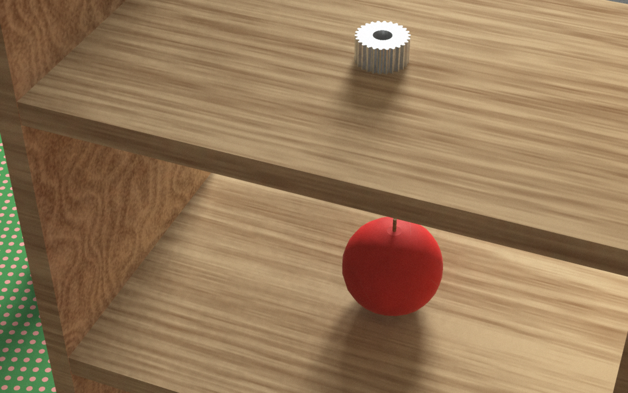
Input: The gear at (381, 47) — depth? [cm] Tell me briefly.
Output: 63.6 centimeters, roughly.
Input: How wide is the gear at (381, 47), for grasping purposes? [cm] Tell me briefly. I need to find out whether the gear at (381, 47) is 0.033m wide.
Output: Roughly 3.1 centimeters.
